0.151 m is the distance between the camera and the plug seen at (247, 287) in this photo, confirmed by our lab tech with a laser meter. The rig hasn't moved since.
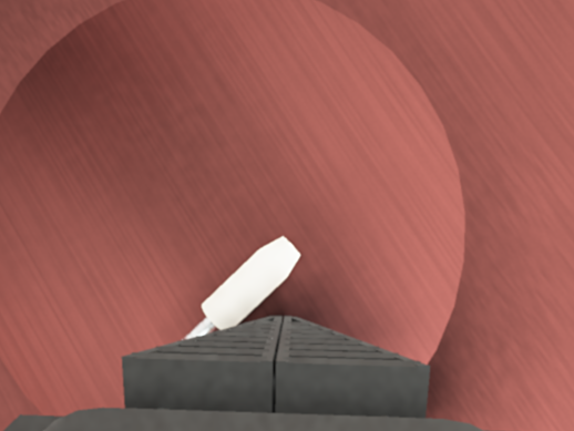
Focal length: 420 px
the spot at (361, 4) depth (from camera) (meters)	0.167
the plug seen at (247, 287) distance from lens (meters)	0.151
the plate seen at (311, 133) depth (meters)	0.168
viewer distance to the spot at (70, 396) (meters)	0.169
